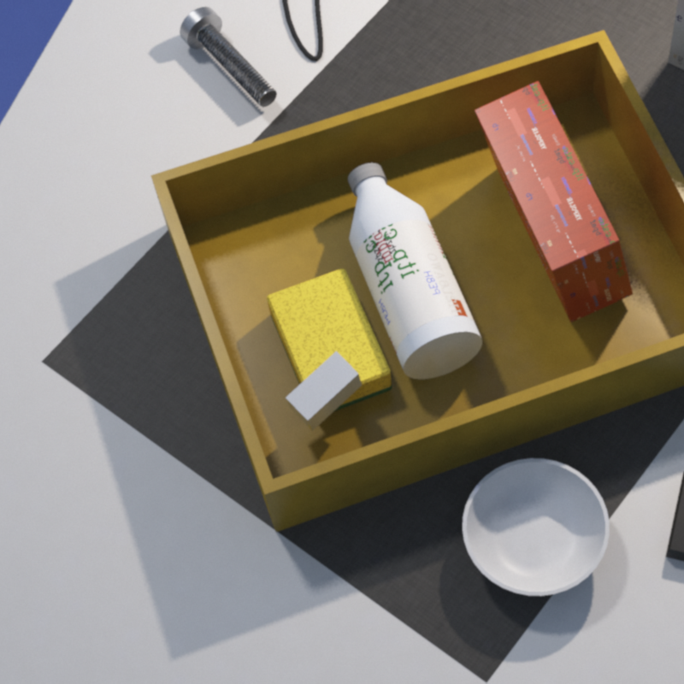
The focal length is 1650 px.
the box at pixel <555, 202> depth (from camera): 1.28 metres
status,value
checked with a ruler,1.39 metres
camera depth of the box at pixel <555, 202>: 1.39 metres
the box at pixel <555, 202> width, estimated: 0.06 metres
